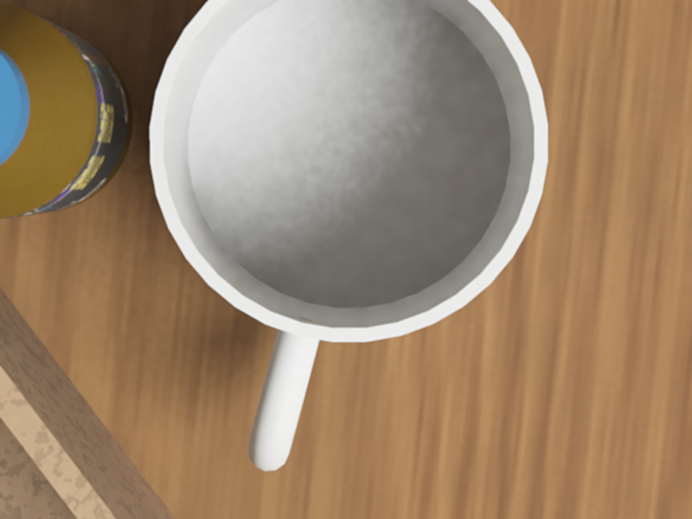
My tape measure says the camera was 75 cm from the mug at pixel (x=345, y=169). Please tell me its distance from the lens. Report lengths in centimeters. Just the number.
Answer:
75
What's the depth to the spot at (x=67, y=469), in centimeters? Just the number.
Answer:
66.7
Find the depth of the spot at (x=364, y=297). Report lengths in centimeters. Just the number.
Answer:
75.1
